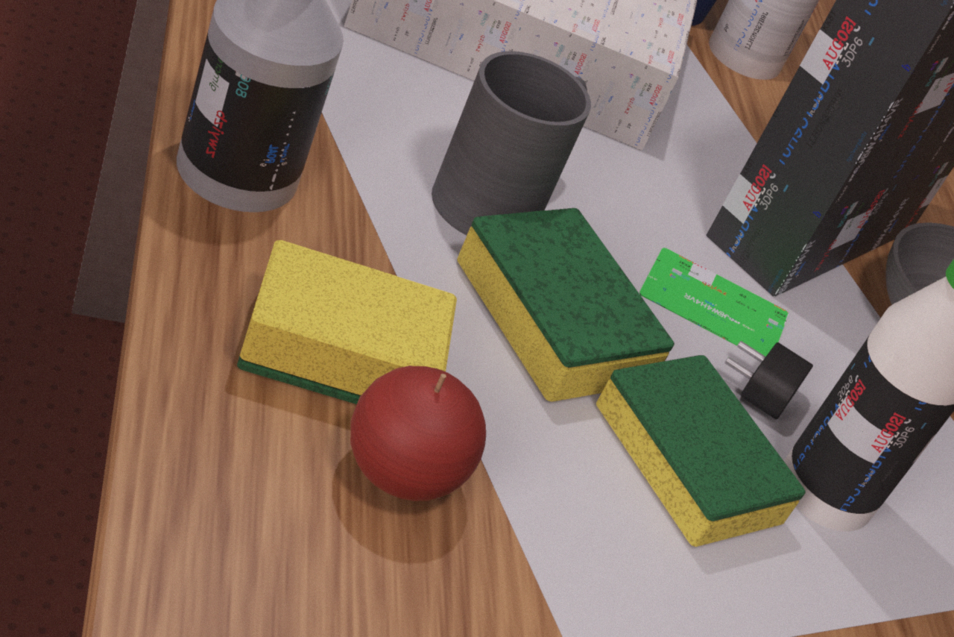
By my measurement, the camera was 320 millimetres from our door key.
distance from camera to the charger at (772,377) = 867 millimetres.
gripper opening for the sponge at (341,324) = 96 millimetres.
